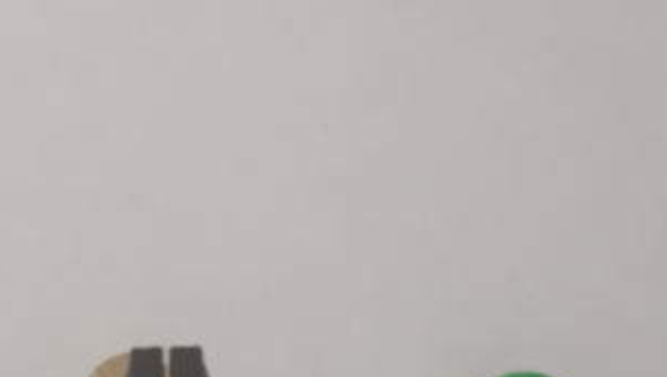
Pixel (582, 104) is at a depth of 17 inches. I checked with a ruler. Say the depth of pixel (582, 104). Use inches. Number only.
17
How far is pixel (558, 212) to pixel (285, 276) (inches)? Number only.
5.2
